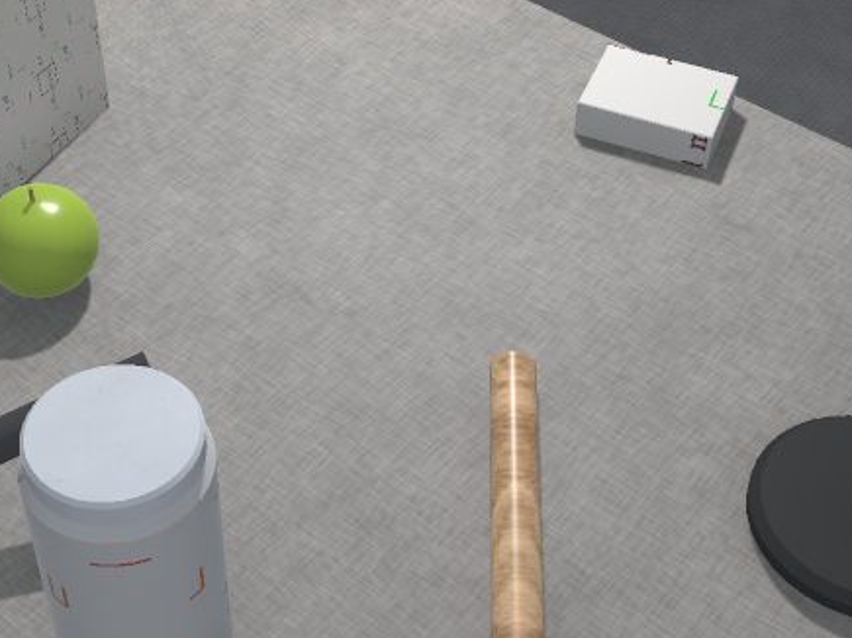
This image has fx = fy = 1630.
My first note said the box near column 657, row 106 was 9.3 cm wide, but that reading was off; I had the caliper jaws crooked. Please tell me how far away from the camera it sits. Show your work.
Real size: about 8.7 cm
Edge pixels: (586, 86), (722, 123)
Apparent size = sqrt((722 - 586)^2 + (123 - 86)^2) = 141 px
Depth = focal length * real size / apparent size = 1630 * 8.7 / 141 = 100.6 cm
